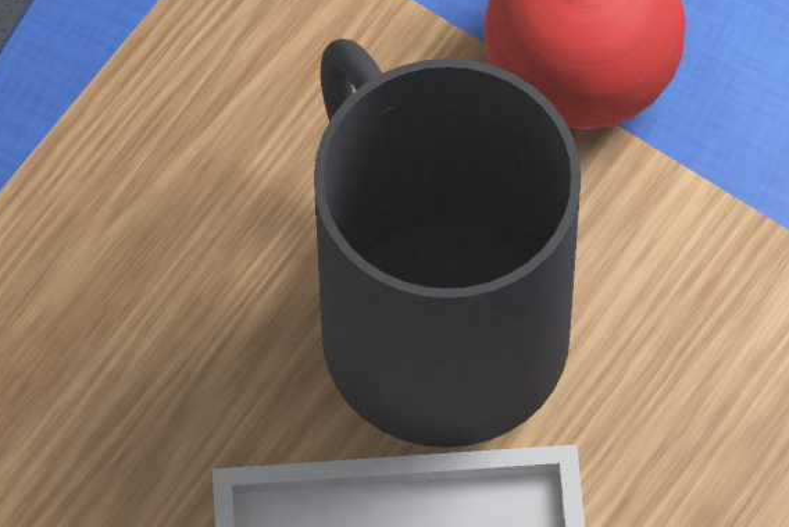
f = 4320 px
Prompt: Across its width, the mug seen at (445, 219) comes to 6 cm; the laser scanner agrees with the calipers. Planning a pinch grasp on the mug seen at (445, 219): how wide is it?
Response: 6 cm

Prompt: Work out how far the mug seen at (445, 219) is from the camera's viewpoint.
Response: 108 cm

